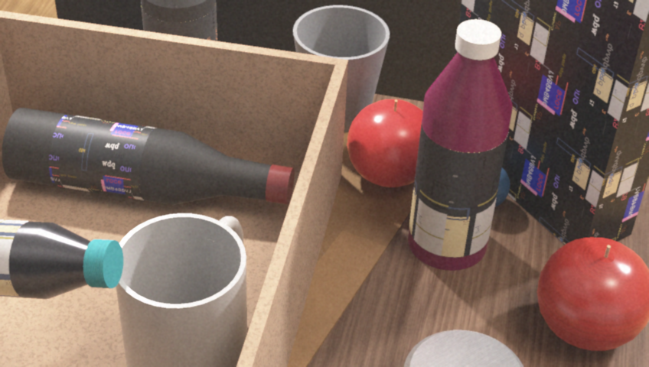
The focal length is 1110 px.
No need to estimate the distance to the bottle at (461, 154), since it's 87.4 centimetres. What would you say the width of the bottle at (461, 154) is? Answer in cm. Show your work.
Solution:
Distance = 87.4 cm (from the question)
Opposite edges: (419, 137), (504, 152)
Size in the image = √((504 - 419)² + (152 - 137)²) = 86 px
Real size = distance · size in the image / focal length = 87.4 · 86 / 1110 = 6.8 cm
